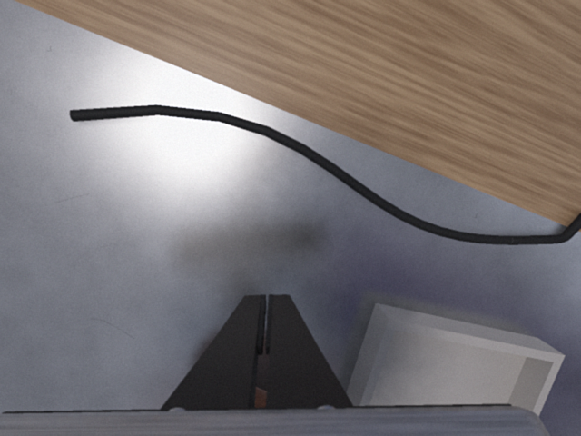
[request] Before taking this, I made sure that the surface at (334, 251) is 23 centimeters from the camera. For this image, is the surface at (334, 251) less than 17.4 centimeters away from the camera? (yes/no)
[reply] no
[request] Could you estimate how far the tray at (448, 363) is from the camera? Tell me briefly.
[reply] Measured from the camera, the tray at (448, 363) is 25.4 centimeters away.
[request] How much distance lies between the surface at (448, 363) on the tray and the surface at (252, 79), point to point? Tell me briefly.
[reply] From the surface at (448, 363) on the tray to the surface at (252, 79) it is 24.8 centimeters.
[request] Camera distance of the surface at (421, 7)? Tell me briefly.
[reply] Relative to the camera, the surface at (421, 7) sits at a depth of 20.8 centimeters.
